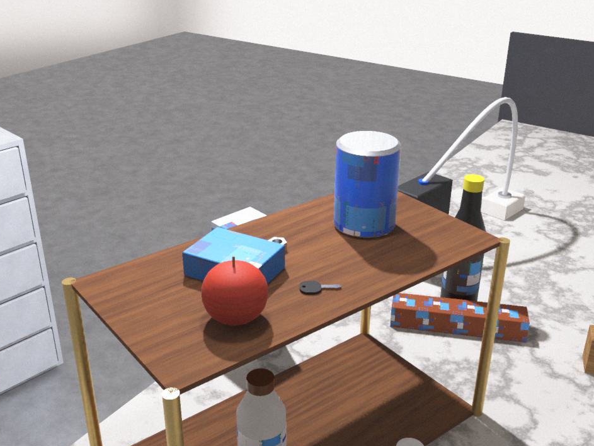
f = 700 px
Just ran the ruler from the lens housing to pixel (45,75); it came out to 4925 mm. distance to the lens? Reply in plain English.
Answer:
No need to estimate: it's 4925 mm.
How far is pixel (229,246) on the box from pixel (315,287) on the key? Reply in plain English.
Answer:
I get 94 mm.
